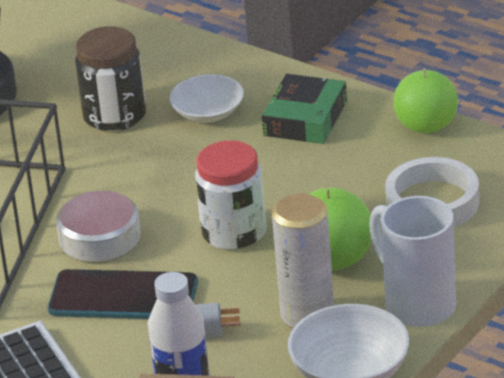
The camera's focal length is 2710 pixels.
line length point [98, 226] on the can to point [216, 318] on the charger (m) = 0.19
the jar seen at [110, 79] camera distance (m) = 2.91
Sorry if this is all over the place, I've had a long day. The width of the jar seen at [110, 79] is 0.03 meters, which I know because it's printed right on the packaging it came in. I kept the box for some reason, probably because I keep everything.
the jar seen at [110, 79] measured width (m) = 0.03
